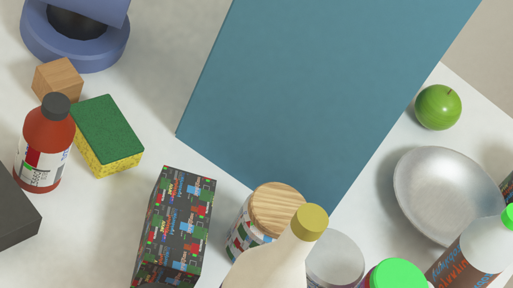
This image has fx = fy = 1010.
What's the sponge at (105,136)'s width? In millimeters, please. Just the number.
67
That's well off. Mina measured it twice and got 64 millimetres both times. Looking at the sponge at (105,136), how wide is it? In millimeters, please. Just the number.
64
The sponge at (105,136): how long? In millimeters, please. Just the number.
93
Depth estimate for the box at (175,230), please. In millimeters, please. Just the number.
1066
